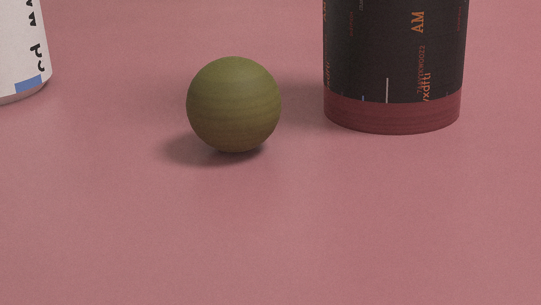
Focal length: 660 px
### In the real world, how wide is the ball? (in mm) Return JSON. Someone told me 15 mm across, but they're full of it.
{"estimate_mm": 38}

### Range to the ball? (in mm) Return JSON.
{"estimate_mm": 254}

